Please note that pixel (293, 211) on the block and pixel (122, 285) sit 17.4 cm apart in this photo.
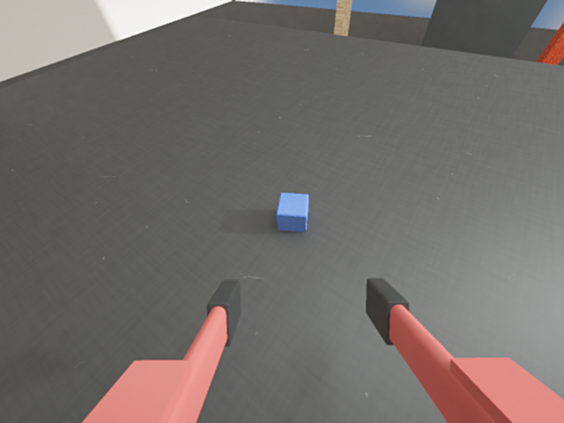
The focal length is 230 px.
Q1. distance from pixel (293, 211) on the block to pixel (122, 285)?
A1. 17.4 cm

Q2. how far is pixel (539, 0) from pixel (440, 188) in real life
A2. about 189.4 cm

